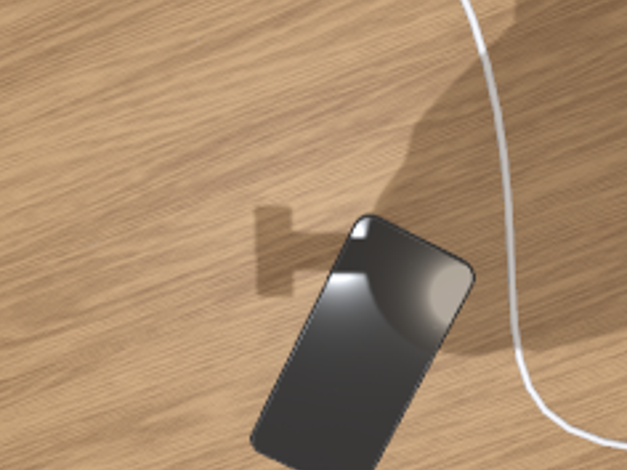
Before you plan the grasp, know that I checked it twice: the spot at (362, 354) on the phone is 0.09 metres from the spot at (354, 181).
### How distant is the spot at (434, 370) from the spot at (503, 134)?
About 0.129 metres.

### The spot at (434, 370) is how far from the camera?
About 0.4 metres.

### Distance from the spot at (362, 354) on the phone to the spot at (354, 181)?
0.09 metres.

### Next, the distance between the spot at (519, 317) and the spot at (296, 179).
About 0.138 metres.

